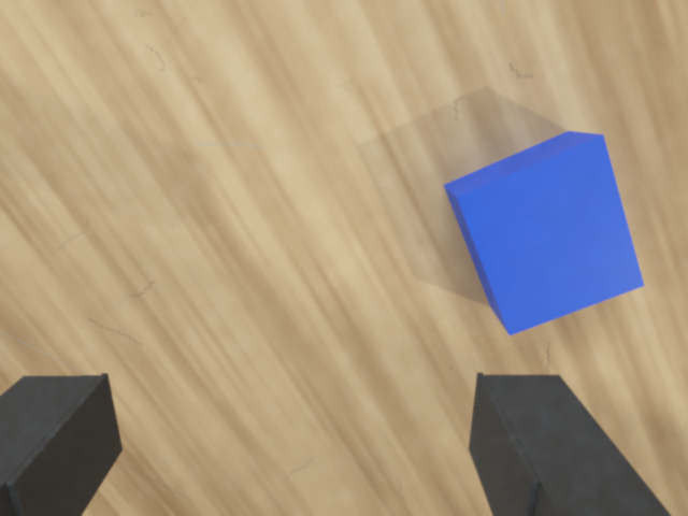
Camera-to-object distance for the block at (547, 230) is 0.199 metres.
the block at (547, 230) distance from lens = 0.199 metres
